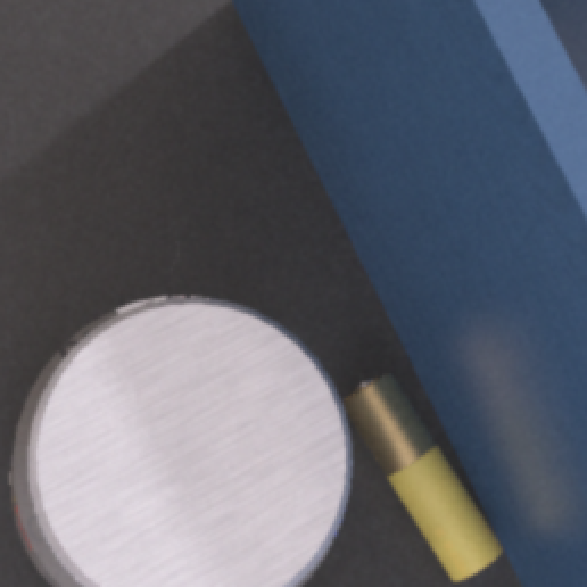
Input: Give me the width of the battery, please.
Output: 17 mm
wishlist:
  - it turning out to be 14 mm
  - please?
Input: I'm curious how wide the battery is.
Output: 17 mm
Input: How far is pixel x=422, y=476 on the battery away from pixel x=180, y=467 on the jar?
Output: 113 mm
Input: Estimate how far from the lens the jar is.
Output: 391 mm
